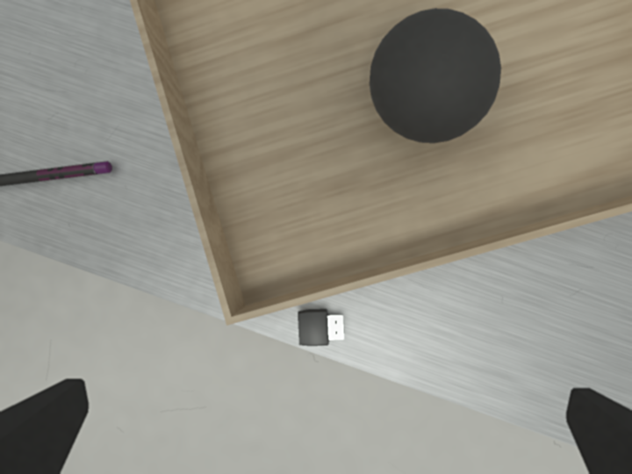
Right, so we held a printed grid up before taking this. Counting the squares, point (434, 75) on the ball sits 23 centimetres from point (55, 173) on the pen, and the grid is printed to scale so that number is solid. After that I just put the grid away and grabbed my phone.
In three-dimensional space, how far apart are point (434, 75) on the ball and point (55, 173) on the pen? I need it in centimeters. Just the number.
23
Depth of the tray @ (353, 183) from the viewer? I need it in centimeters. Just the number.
29.2
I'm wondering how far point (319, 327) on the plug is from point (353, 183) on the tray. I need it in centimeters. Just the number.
8.8
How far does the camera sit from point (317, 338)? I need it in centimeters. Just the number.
29.3
